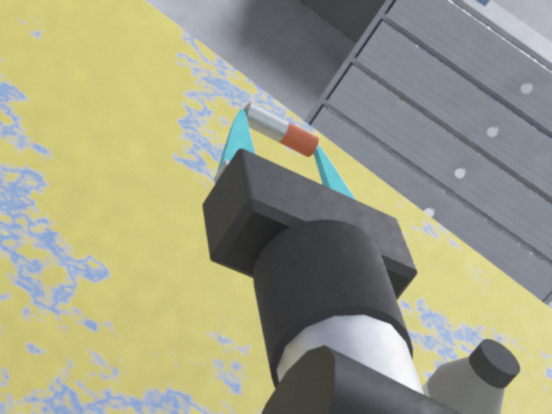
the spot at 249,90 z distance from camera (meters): 1.113
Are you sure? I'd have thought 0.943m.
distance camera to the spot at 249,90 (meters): 1.113
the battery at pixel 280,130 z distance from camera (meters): 0.725
